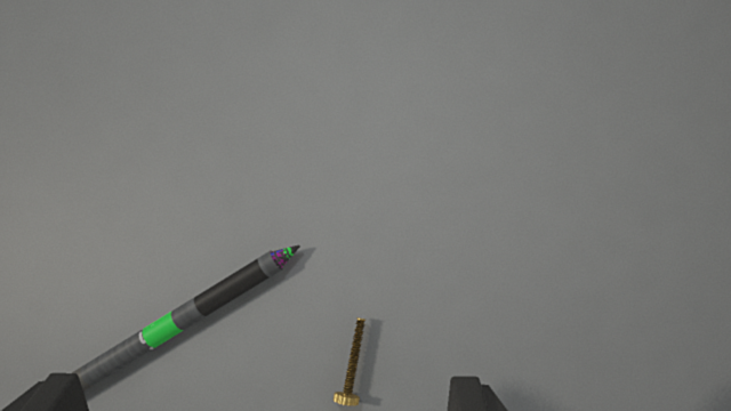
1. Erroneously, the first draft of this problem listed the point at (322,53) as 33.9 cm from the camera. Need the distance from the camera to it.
22 cm.
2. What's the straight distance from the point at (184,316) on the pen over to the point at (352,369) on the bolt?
7.1 cm.
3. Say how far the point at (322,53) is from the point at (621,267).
15.1 cm.
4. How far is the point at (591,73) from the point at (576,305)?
9.2 cm.
